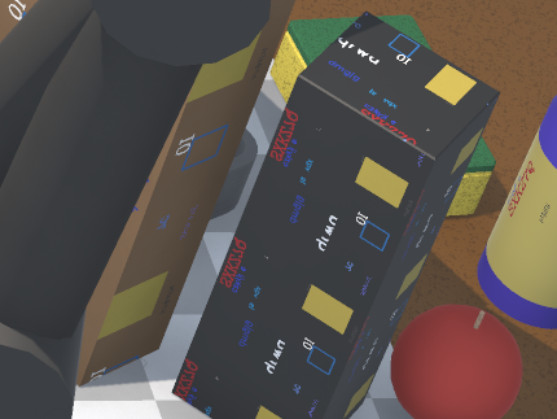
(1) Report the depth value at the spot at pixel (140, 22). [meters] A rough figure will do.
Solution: roughly 1.6 m
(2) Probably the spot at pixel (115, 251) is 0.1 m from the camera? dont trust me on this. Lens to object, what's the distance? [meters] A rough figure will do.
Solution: roughly 1.9 m
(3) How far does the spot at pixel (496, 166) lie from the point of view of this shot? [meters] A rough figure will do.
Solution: roughly 2.2 m
